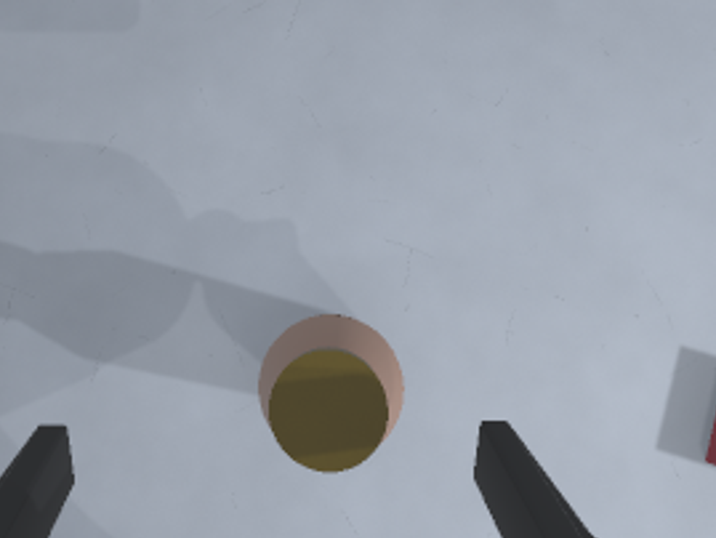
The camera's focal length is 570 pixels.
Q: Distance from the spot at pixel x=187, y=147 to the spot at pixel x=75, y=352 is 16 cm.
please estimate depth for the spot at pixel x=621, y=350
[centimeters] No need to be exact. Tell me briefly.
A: The depth is 39 cm.
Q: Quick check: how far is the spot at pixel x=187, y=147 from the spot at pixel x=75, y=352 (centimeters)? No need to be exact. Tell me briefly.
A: It comes to 16 cm.
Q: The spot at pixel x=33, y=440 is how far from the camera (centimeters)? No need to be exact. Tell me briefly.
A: It's 14 cm away.
